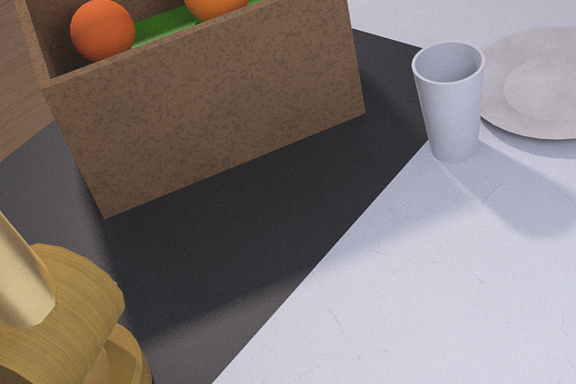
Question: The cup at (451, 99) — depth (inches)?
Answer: The range from the camera to the cup at (451, 99) is 30.7 inches.

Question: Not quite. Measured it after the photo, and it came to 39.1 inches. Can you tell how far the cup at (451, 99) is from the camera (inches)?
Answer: Relative to the camera, the cup at (451, 99) sits at a depth of 39.1 inches.

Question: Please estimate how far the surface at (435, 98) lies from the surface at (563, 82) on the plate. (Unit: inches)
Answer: Measured in 3D, the distance from the surface at (563, 82) on the plate to the surface at (435, 98) is 9.7 inches.

